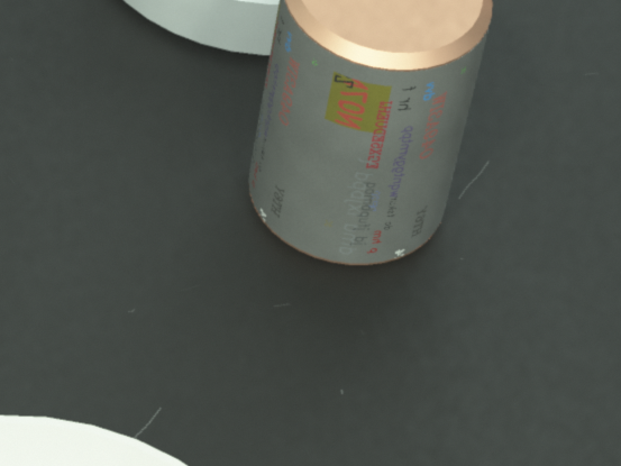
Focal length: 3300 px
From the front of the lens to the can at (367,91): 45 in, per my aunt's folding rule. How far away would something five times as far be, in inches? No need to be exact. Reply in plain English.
That would be 225 in.

